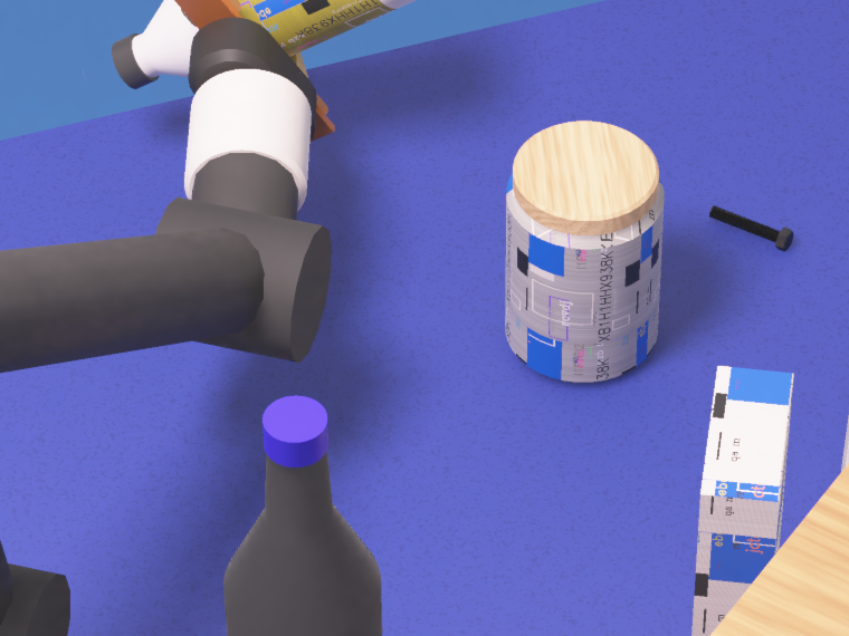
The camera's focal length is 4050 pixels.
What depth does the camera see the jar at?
2.24 meters

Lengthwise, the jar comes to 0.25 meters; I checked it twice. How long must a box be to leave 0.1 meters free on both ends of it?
0.45 meters

